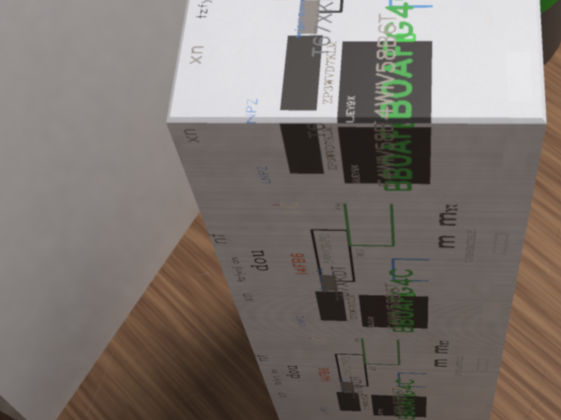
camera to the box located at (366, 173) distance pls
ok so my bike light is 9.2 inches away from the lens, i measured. 7.7 inches
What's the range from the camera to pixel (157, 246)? 15.4 inches
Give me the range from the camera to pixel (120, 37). 12.3 inches
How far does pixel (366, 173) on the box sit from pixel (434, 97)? 0.9 inches
